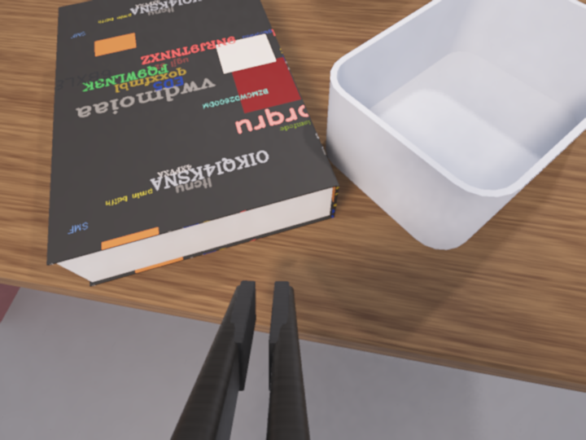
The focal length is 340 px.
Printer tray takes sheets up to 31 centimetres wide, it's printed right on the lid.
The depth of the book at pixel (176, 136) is 18.1 centimetres.
